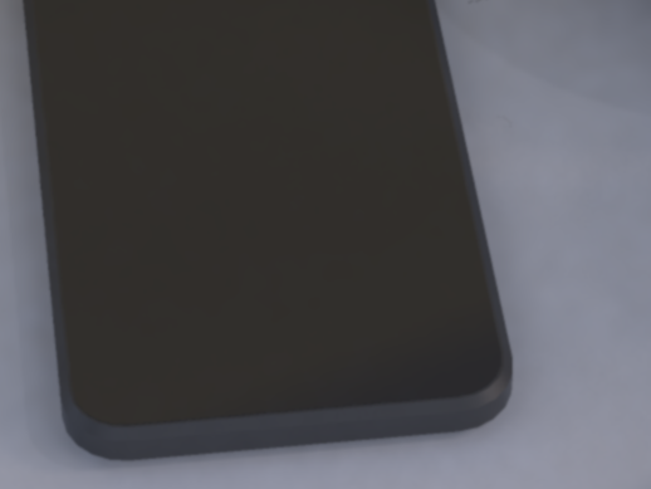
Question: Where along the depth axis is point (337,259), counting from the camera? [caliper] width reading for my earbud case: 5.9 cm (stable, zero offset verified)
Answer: 57.9 cm.

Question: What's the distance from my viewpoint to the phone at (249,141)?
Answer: 59.8 cm.

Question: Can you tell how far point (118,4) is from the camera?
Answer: 62.3 cm.

